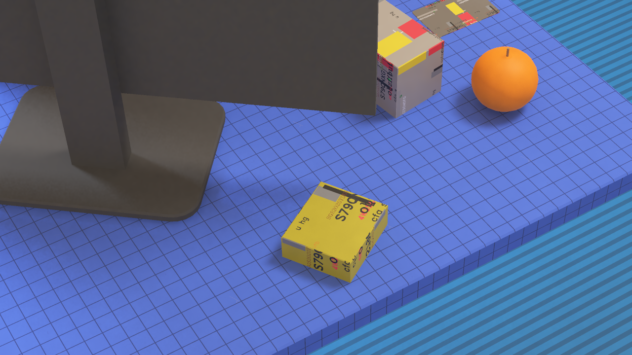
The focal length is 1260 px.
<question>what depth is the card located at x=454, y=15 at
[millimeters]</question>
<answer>1429</answer>
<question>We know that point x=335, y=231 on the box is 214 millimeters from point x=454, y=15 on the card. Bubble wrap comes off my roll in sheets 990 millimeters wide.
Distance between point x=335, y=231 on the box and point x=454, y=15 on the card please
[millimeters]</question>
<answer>214</answer>
